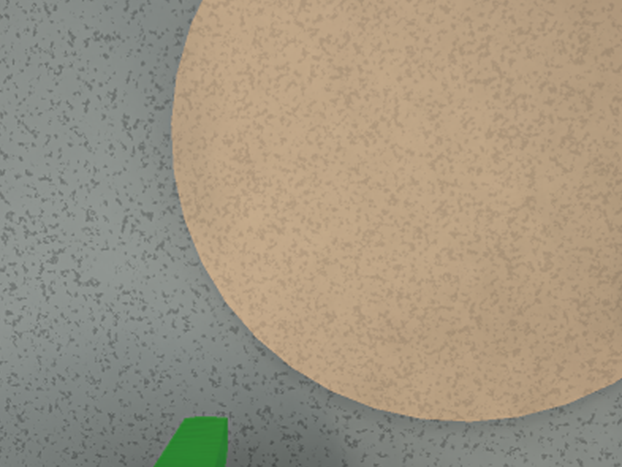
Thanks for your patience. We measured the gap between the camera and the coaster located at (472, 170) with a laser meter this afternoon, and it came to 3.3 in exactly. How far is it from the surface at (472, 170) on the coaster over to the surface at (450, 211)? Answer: About 0.2 in.
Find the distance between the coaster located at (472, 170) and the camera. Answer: 3.3 in.
